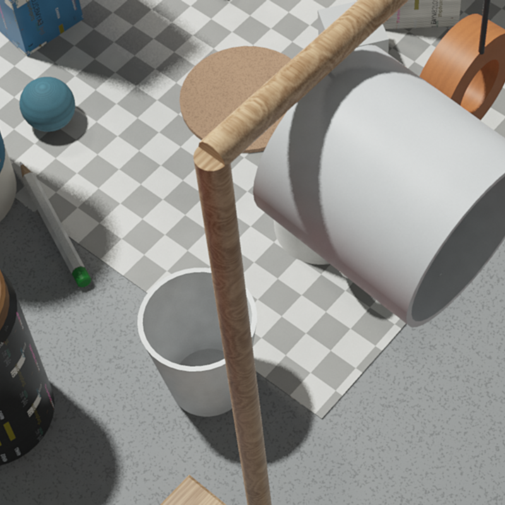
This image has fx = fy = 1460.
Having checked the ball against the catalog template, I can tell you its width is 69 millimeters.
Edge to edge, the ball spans 69 millimeters.
